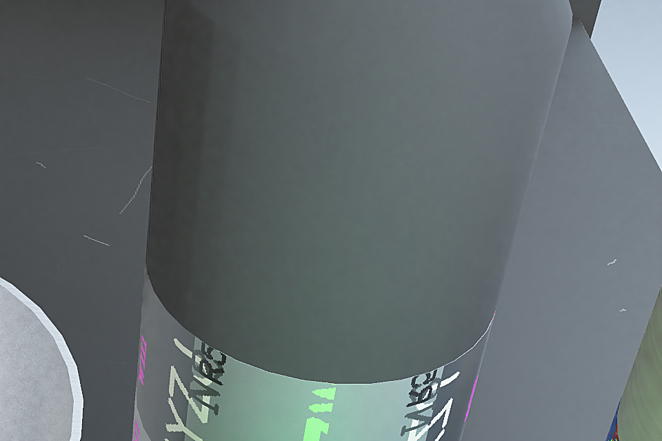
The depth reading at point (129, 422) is 48.4 centimeters.
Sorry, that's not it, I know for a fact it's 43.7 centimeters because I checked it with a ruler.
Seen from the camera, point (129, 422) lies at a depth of 43.7 centimeters.
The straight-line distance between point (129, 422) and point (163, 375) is 16.7 centimeters.
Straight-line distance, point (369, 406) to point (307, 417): 1.3 centimeters.
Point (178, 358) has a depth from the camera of 26.9 centimeters.
